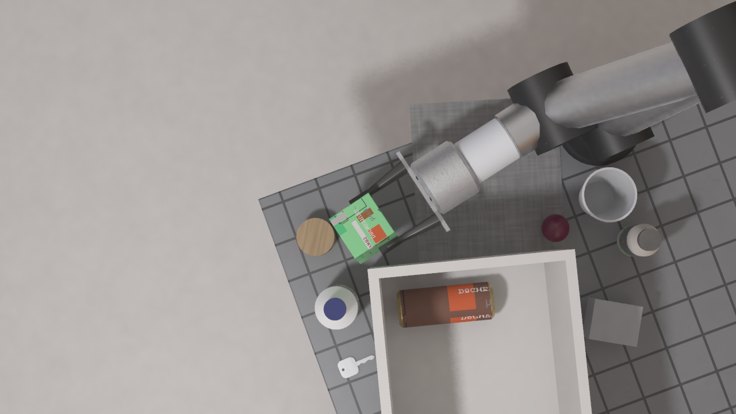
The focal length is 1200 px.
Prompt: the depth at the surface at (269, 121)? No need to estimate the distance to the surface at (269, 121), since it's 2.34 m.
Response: 2.34 m.

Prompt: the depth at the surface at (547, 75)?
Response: 1.57 m.

